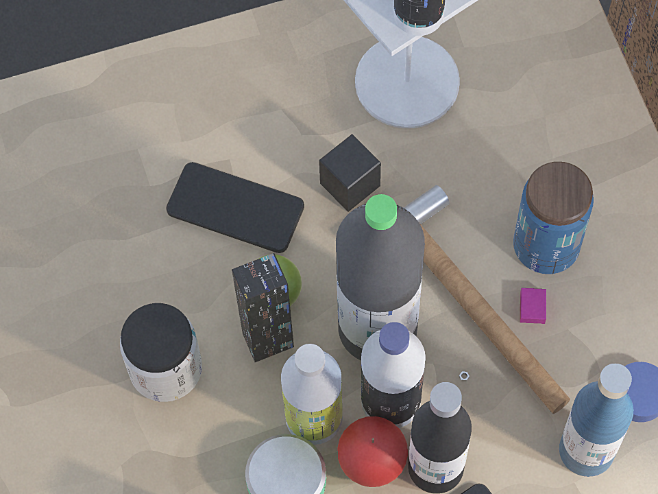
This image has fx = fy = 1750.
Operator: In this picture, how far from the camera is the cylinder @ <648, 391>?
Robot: 1.89 m
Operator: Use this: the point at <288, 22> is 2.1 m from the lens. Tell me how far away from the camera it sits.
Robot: 2.1 m
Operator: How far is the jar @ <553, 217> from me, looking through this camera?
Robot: 1.83 m
